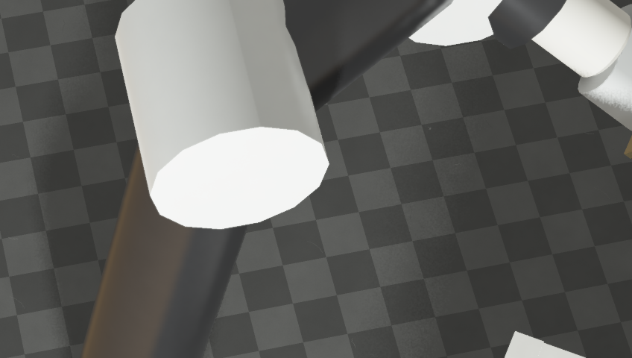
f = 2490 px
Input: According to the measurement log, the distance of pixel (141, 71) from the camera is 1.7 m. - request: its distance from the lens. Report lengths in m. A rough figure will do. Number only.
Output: 1.7
